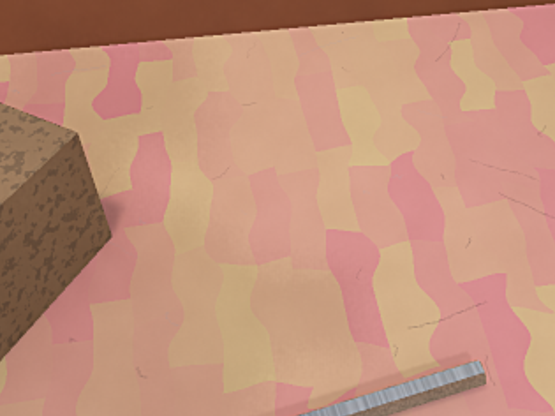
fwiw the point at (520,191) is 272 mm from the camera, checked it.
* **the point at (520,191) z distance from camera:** 272 mm.
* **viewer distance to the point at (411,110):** 303 mm.
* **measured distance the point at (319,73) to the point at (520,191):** 97 mm.
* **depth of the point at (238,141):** 296 mm.
